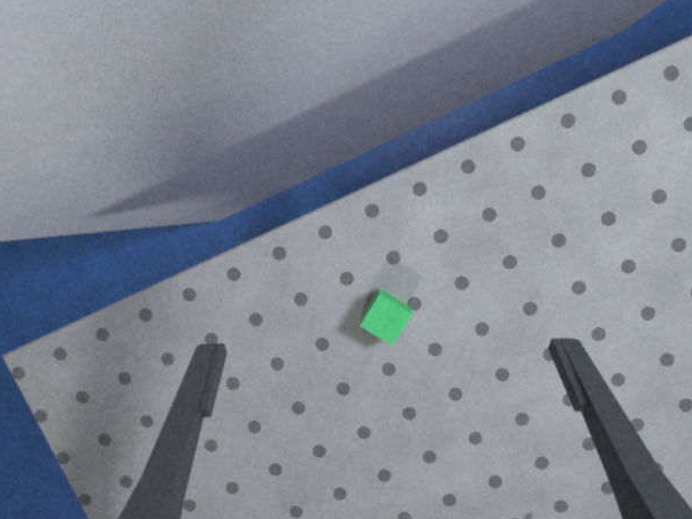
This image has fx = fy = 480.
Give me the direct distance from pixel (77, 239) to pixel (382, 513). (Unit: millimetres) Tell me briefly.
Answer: roughly 1282mm
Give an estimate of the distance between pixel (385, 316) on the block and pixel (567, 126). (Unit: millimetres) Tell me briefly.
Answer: roughly 243mm
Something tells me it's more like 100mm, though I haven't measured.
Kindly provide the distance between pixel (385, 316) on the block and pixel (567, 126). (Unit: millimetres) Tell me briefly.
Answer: 243mm or so.
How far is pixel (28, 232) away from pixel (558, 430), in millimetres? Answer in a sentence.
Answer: They're about 642mm apart.
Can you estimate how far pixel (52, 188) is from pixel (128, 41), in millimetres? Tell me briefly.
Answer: approx 259mm
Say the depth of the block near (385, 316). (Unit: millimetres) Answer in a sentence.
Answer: Its depth is about 438mm.
